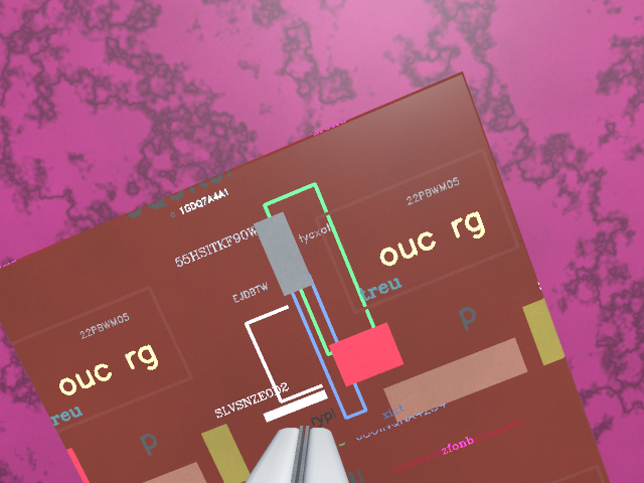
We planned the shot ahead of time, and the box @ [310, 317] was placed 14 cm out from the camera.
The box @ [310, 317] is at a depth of 14 cm.
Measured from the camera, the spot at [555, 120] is 16 cm away.
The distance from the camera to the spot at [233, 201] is 14 cm.
